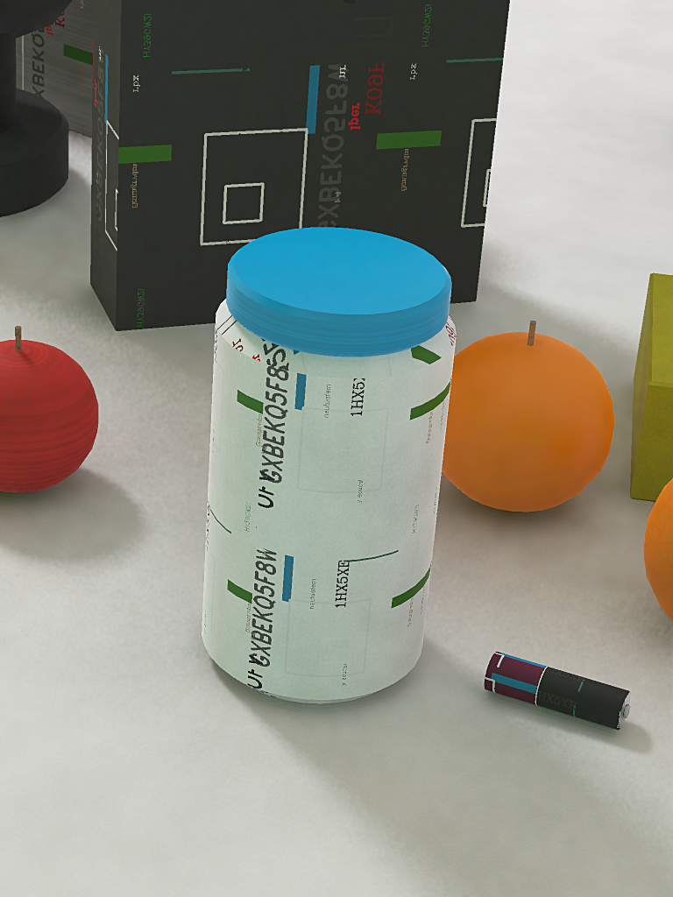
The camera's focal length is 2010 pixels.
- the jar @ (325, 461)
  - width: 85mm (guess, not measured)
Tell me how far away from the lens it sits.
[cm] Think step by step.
Actual span: about 7.9 cm
Opposite edges: (209, 459), (441, 472)
Span in pixels = sqrt((441 - 209)^2 + (472 - 459)^2) = 232 px
Depth = focal length * actual span / span in pixels = 2010 * 7.9 / 232 = 68.4 cm
